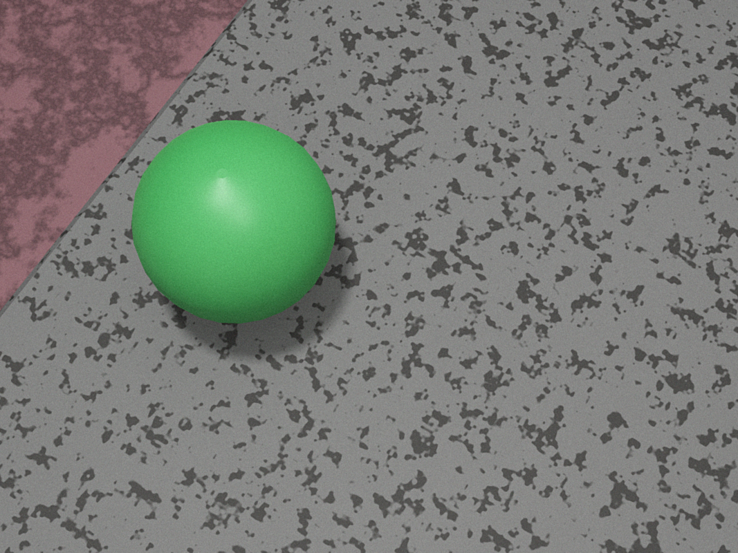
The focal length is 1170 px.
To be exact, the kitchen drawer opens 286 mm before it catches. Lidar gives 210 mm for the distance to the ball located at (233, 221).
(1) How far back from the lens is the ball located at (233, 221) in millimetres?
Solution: 210 mm
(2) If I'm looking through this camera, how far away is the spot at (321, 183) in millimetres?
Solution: 223 mm
